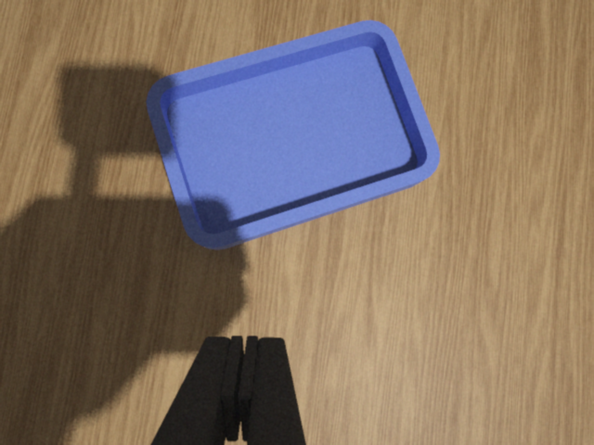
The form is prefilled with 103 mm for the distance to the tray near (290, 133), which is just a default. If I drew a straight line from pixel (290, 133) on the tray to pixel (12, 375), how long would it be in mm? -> Roughly 200 mm.
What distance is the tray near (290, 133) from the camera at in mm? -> Roughly 239 mm.
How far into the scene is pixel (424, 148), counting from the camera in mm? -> Roughly 229 mm.
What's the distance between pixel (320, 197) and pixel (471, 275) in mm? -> Roughly 100 mm.
